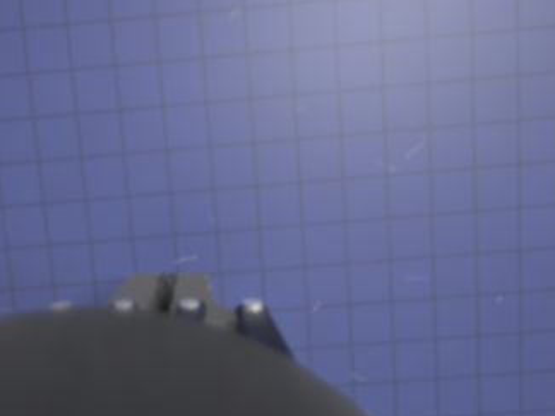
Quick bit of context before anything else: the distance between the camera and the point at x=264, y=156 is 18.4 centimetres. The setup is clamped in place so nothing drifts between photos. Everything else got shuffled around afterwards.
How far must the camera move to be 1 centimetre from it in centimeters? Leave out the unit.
17.4
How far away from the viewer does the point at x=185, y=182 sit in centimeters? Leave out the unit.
17.9
